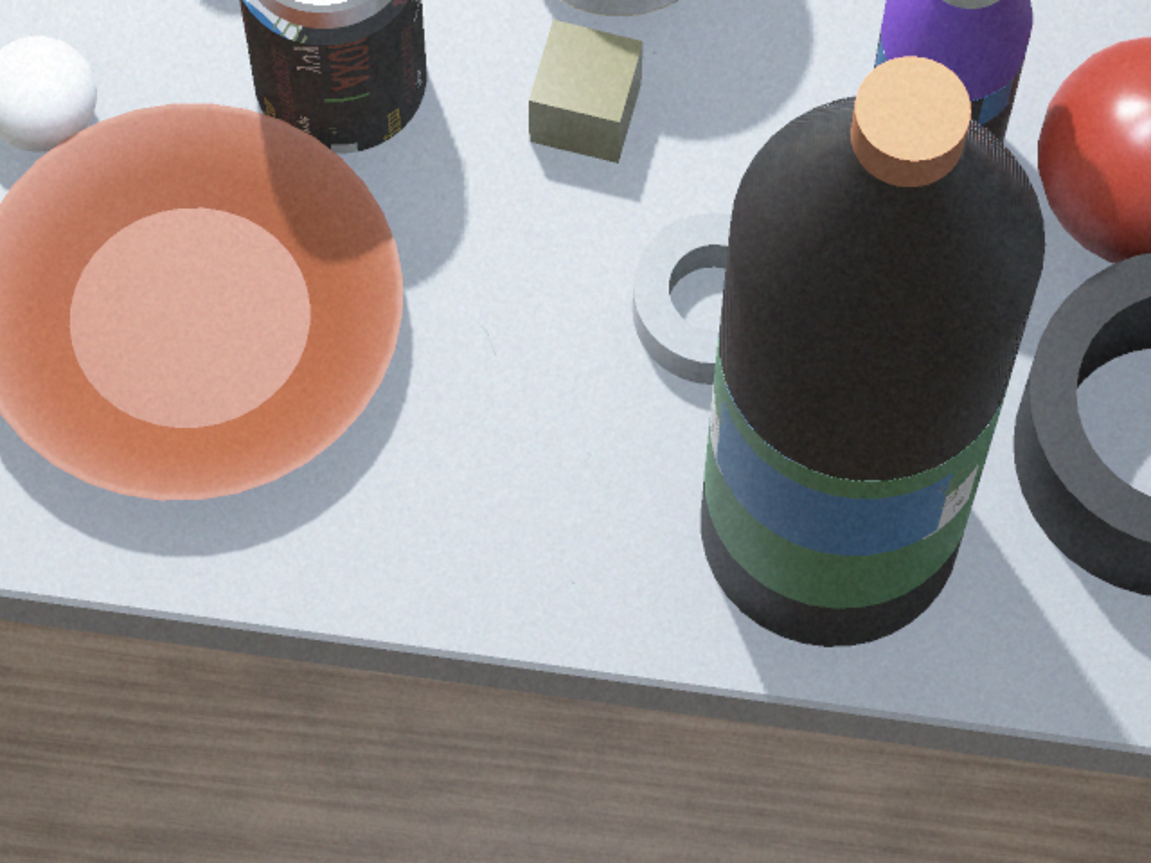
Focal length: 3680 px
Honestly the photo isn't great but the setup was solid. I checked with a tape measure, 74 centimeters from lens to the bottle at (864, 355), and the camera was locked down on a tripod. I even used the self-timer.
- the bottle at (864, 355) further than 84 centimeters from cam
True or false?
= false
